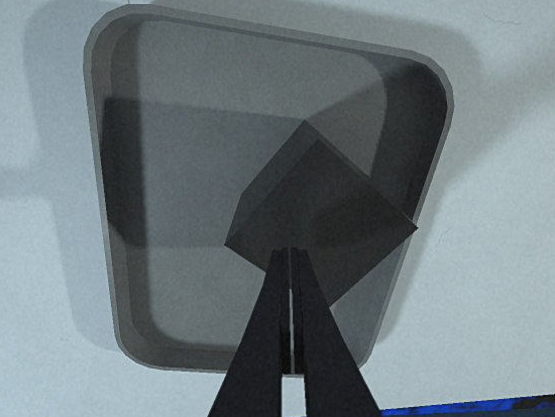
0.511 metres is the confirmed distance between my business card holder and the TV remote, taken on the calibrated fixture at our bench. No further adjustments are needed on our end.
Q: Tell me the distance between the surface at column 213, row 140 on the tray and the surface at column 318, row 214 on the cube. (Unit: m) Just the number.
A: 0.068
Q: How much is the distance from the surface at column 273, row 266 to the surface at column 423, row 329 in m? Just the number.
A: 0.161
